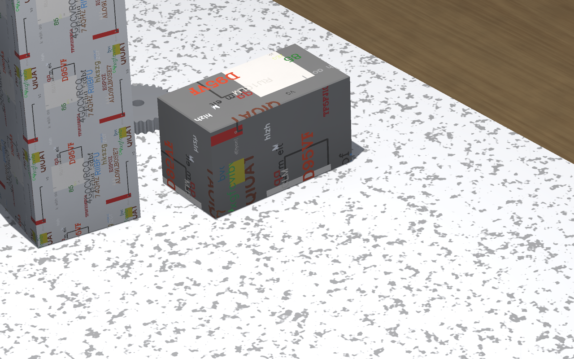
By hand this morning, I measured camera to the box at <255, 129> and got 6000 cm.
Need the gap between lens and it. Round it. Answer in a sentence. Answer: I think there's been a mix-up: it looks like 174 cm, not 6000 cm.
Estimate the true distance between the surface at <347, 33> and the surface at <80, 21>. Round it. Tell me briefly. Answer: Estimated: 194 cm.
